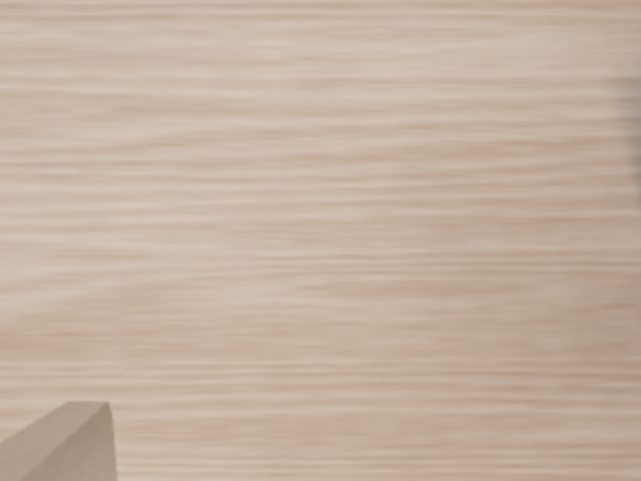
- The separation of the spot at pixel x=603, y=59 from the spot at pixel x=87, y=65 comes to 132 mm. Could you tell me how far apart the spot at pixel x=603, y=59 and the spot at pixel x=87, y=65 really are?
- 132 mm
